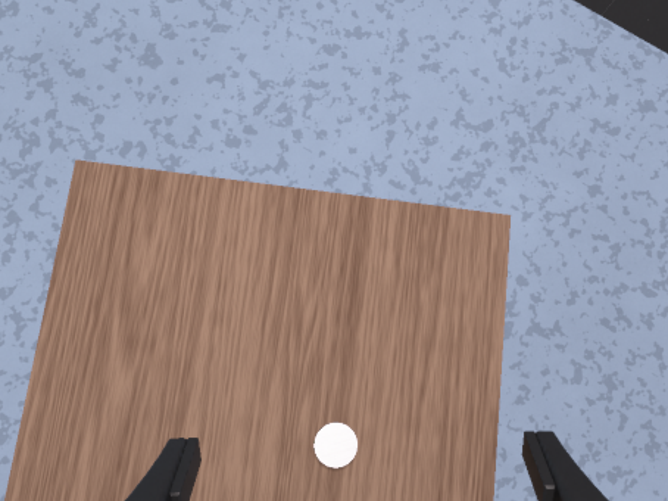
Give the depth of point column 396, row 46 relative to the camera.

Close to 35.3 centimetres.

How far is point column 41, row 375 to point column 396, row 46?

Around 23.7 centimetres, point to point.

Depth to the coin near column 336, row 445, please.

30.8 centimetres from the camera.

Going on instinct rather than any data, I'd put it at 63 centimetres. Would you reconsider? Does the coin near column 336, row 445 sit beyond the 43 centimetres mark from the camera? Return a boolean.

False

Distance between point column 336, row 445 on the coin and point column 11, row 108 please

My estimate is 22.7 centimetres.

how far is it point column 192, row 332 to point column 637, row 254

I get 22.4 centimetres.

